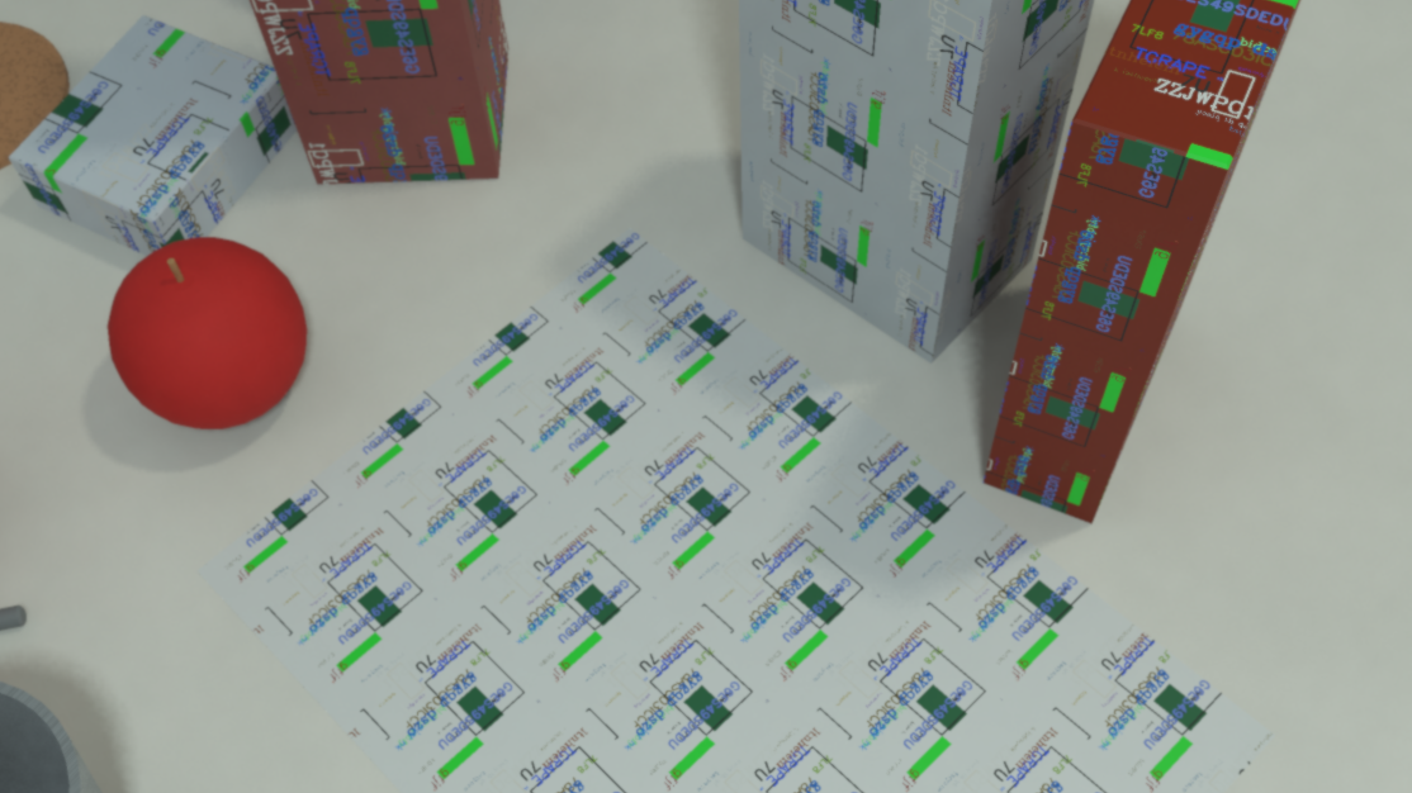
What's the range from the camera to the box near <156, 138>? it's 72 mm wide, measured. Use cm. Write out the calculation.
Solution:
Actual span = 7.2 cm (as stated)
Edge pixels: (80, 224), (241, 54)
Span in the image = √((241 − 80)² + (224 − 54)²) = 234 px
Focal length ≈ 1580 px
Depth = focal length × actual span ÷ span in the image = 1580 × 7.2 ÷ 234 = 48.6 cm
